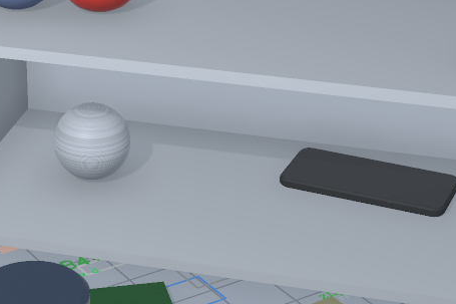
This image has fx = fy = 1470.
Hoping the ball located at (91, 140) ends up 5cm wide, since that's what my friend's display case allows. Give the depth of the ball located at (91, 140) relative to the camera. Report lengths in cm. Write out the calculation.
Actual size ≈ 6.4 cm
Endpoints: (54, 140), (129, 140)
Apparent size = 129 - 54 = 75 px
Distance from the camera = focal length * actual size / apparent size = 1470 * 6.4 / 75 = 125.4 cm
